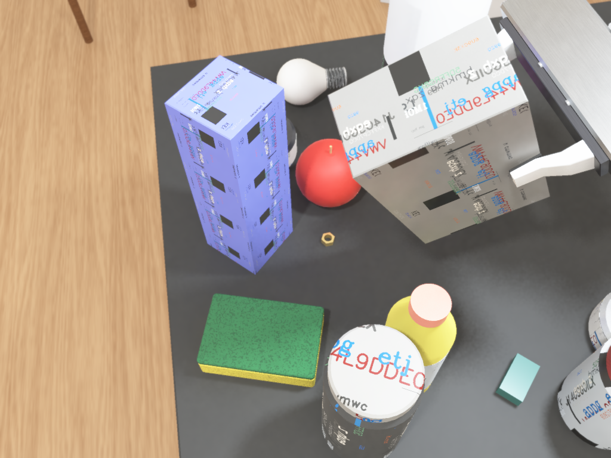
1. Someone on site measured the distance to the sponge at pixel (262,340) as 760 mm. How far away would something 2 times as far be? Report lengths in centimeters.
152 cm.
